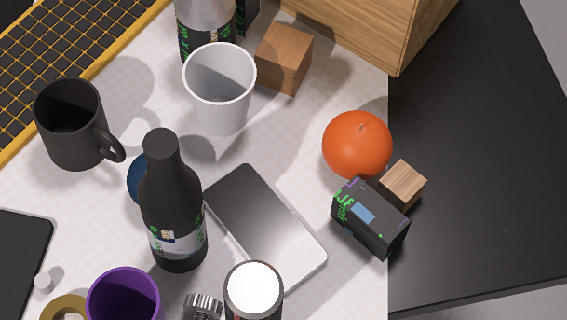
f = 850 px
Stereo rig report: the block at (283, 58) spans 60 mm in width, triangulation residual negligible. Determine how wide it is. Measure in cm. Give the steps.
Actual span = 6.0 cm (from the question)
Answer: 6.0 cm
